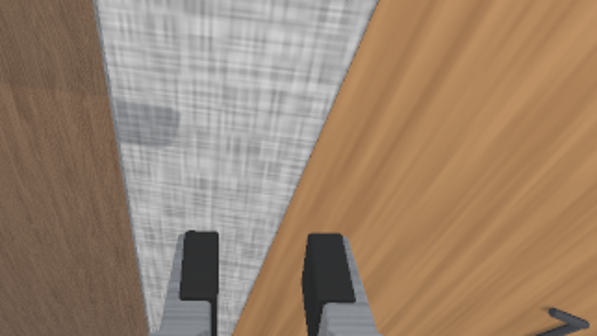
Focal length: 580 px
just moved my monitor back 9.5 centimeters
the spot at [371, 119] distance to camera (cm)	17.1
